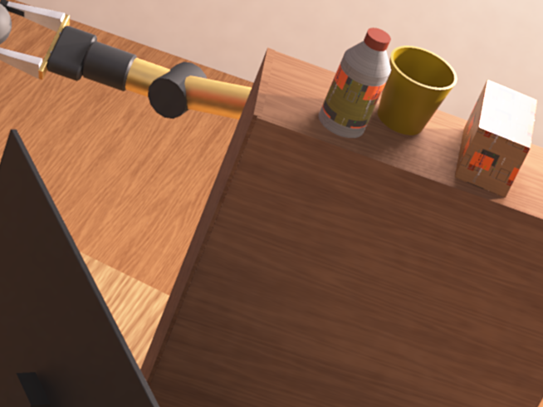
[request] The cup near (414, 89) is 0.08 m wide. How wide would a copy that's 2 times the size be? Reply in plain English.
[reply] Going by the figure you gave, it's 0.16 m.
